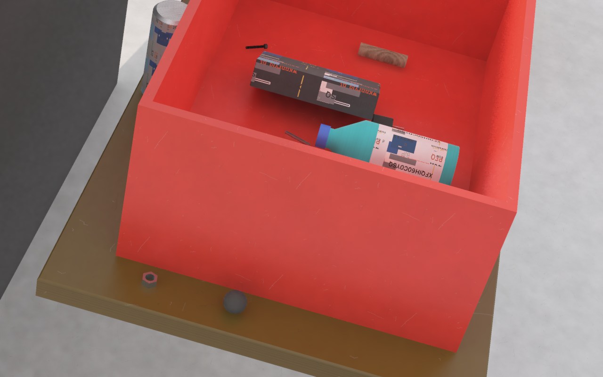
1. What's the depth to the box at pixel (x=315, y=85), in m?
approx. 1.63 m
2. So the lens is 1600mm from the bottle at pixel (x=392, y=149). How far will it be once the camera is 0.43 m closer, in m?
1.17 m
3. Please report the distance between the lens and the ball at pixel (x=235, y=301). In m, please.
approx. 1.41 m
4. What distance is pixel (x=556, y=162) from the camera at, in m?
approx. 2.9 m
